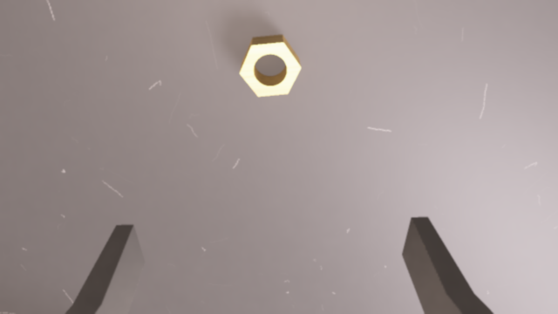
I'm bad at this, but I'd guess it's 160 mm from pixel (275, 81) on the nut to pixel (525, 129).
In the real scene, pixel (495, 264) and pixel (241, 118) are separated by 224 mm, point to point.
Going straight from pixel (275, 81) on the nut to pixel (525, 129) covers 149 mm.
